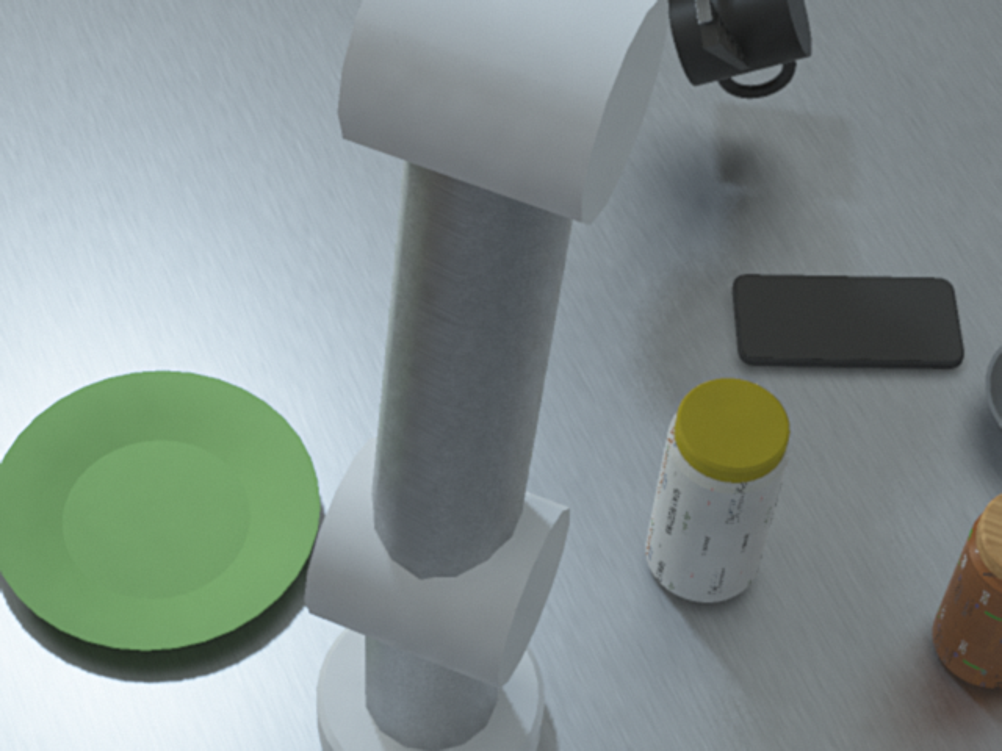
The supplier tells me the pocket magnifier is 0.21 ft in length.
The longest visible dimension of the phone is 0.5 ft.
